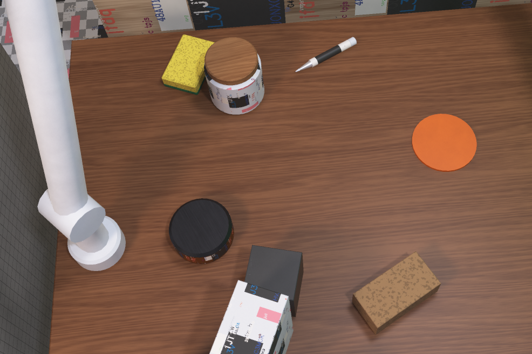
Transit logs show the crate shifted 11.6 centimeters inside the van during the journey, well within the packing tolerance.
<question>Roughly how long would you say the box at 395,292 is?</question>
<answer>10.7 centimeters.</answer>
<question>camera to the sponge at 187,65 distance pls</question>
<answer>112.5 centimeters.</answer>
